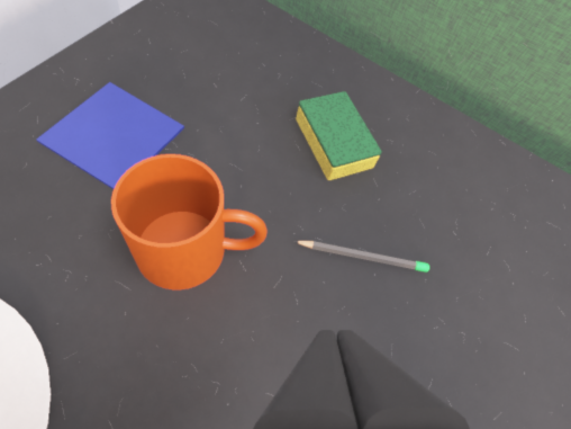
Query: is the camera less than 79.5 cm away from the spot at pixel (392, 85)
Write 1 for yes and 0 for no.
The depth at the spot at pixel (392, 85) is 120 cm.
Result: 0
